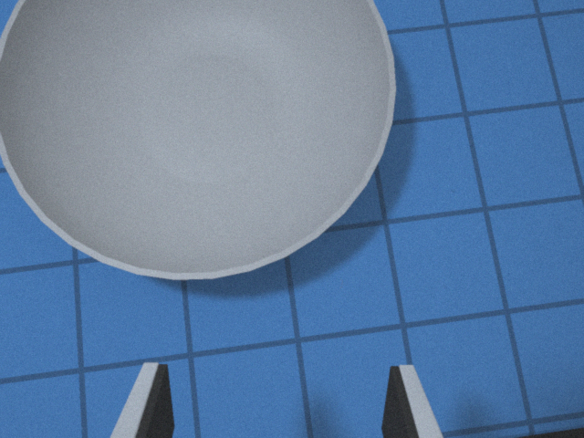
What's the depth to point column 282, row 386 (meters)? 0.273 m.
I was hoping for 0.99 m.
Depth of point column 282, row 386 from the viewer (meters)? 0.273 m.
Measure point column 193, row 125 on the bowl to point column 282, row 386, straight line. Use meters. 0.156 m.
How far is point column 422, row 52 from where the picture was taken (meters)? 0.311 m.
